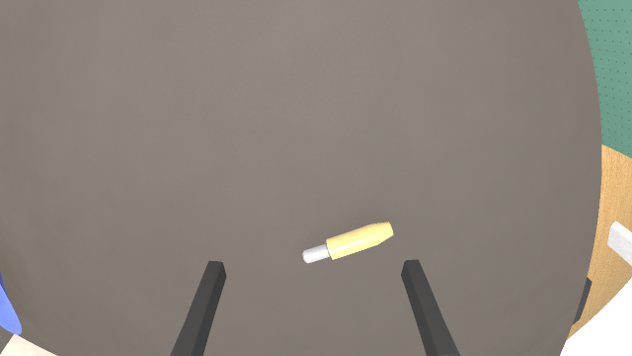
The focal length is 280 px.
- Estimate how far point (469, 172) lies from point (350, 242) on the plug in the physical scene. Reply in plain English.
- Straight line: 57 mm.
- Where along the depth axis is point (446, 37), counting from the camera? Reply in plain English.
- Looks like 81 mm.
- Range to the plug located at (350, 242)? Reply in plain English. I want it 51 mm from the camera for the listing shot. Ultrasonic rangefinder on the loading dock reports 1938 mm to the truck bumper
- The depth is 102 mm.
